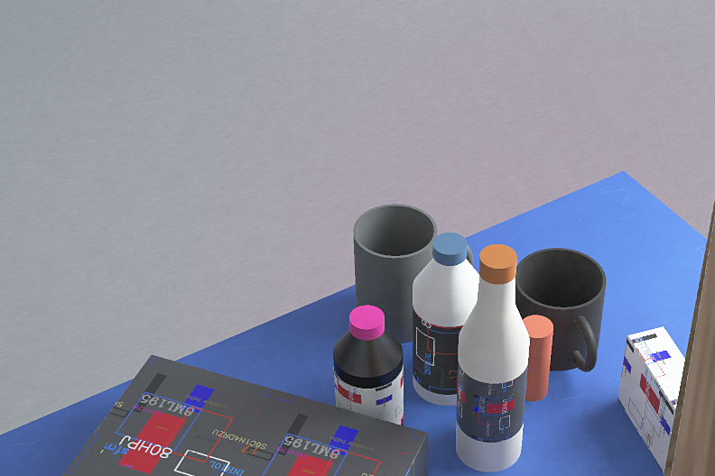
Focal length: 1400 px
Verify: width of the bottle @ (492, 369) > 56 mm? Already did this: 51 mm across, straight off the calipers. no
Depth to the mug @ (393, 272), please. roughly 1143 mm
